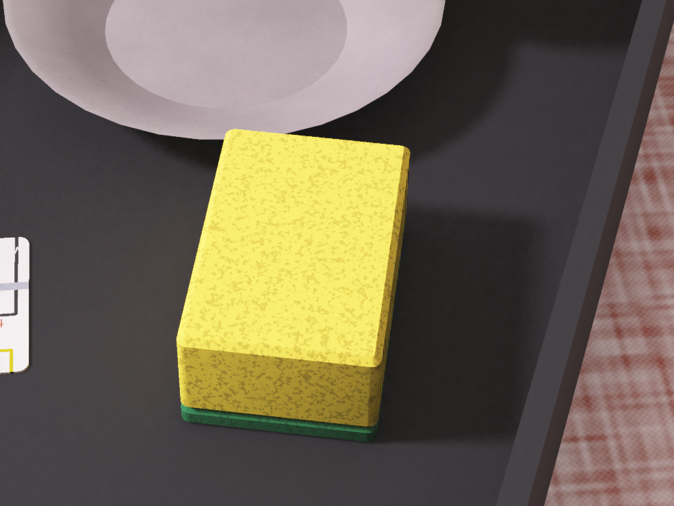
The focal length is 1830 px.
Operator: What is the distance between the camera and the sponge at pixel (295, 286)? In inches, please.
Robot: 20
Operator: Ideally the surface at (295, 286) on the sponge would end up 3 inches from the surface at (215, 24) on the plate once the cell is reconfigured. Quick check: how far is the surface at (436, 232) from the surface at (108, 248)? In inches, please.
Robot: 4
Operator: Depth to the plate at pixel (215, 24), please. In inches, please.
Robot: 25
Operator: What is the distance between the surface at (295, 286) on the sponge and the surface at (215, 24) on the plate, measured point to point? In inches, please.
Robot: 6
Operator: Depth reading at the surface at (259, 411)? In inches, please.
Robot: 20
